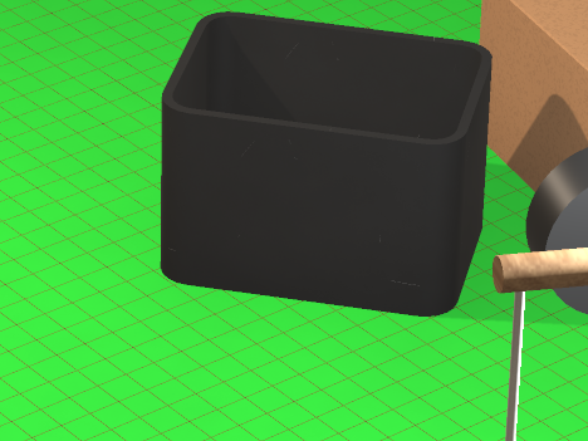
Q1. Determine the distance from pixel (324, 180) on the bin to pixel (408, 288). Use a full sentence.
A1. The 3D distance between pixel (324, 180) on the bin and pixel (408, 288) comes to 0.06 metres.

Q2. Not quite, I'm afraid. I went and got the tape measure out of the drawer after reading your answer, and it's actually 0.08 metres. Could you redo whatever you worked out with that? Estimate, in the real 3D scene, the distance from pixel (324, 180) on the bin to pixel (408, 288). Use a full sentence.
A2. Between pixel (324, 180) on the bin and pixel (408, 288), the distance is 0.08 metres.

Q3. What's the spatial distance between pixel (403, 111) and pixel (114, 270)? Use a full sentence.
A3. Measured point to point, pixel (403, 111) and pixel (114, 270) are 0.19 metres apart.

